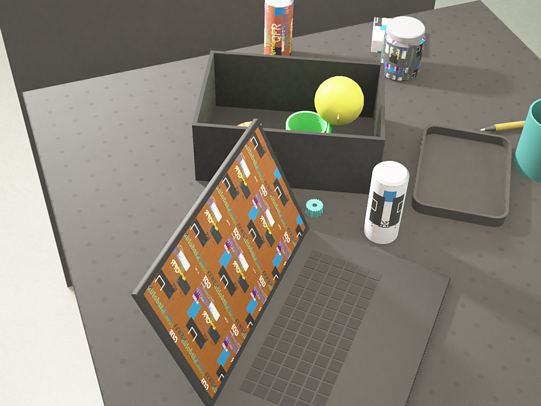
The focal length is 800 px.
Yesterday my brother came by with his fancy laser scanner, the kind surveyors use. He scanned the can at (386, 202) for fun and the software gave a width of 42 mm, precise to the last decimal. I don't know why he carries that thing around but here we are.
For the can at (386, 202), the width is 42 mm.
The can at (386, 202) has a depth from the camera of 955 mm.
